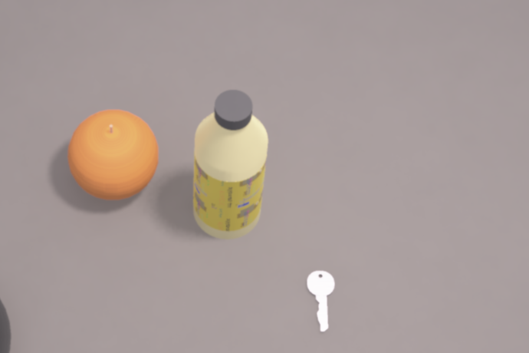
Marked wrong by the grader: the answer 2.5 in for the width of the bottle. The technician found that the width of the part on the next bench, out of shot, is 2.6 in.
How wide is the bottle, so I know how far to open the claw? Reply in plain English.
Edge to edge, the bottle spans 2.3 in.

